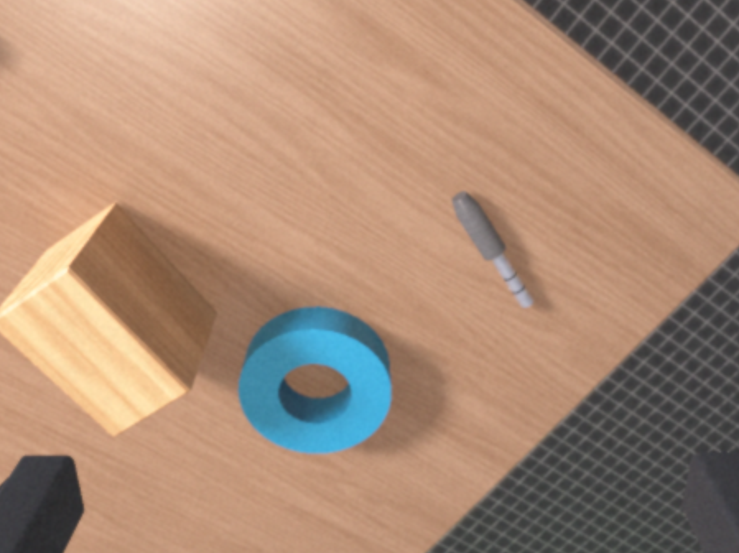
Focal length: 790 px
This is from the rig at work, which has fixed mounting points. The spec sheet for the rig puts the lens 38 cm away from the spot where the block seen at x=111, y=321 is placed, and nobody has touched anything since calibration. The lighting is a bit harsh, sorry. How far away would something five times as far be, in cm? 190 cm
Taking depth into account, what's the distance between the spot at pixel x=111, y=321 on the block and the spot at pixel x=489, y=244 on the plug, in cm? 19.9 cm
